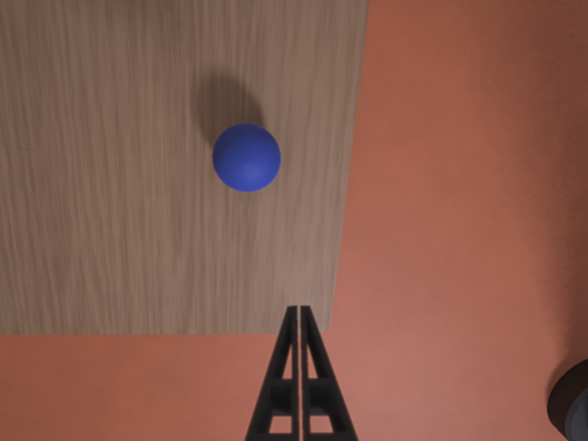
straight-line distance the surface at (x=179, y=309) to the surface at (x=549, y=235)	0.28 meters
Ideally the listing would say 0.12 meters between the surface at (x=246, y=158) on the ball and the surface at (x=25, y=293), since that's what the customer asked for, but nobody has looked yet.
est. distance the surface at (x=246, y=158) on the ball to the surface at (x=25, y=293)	0.18 meters
